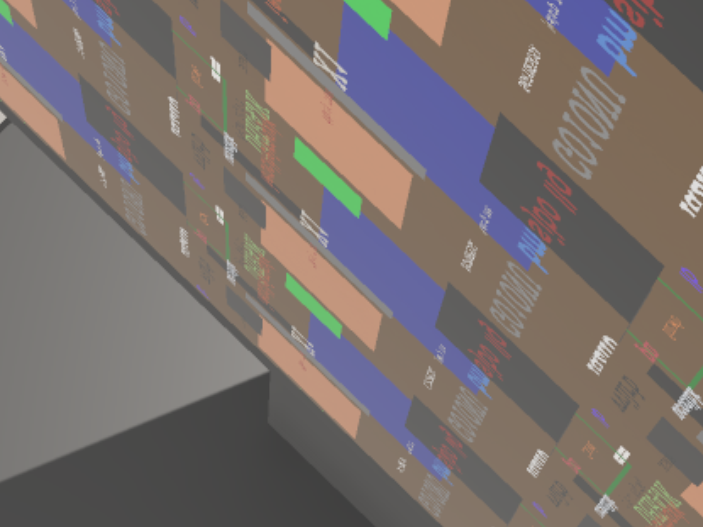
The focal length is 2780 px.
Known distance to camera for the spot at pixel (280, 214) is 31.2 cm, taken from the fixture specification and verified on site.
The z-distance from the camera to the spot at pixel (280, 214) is 31.2 cm.
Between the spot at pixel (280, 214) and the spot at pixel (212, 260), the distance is 5.4 cm.
